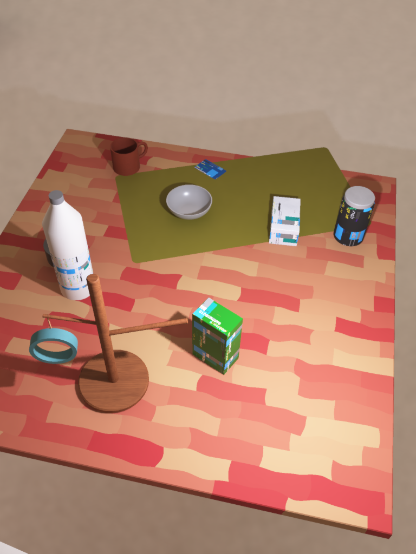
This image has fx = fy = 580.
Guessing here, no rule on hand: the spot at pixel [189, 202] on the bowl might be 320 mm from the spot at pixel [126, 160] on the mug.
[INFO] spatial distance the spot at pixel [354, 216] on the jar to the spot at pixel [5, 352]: 920 mm
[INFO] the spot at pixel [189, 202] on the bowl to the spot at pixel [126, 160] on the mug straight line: 228 mm
